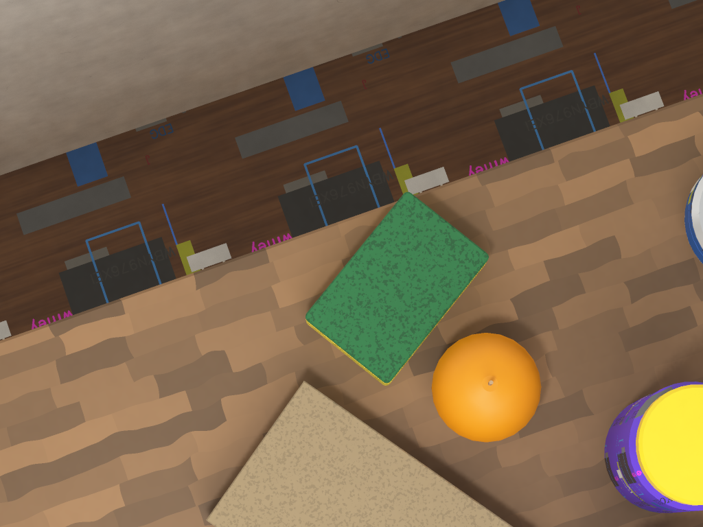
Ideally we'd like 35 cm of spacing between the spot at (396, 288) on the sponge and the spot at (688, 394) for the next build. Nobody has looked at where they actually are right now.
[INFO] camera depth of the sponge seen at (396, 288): 127 cm
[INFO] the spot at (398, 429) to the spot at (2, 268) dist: 104 cm
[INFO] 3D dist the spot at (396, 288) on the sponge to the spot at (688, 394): 21 cm
